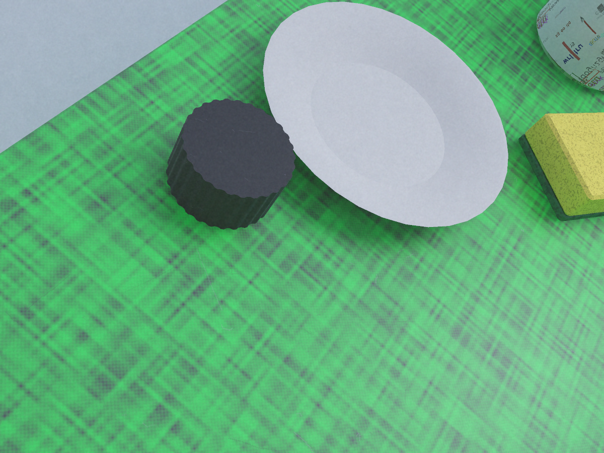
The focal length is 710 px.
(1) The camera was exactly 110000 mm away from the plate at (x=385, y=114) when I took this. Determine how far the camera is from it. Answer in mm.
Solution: I think there's been a mix-up: it looks like 439 mm, not 110000 mm.
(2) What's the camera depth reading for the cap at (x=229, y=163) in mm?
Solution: 338 mm
